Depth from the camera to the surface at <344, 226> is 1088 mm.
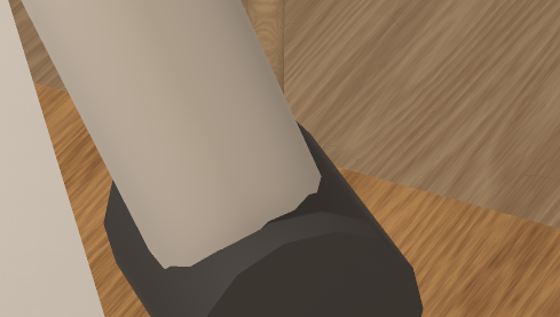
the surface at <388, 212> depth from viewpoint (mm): 1505
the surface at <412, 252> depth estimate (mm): 1479
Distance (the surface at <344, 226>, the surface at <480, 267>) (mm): 389
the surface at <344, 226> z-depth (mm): 1088
